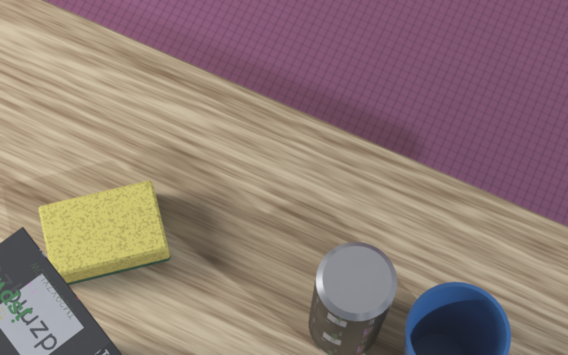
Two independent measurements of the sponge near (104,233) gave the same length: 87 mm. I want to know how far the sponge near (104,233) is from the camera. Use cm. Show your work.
Physical span = 8.7 cm (given)
Endpoints: (46, 247), (161, 220)
Span in pixels = sqrt((161 - 46)^2 + (247 - 220)^2) = 118 px
Focal length: about 1200 px
Distance = focal length * physical span / span in pixels = 1200 * 8.7 / 118 = 88.5 cm
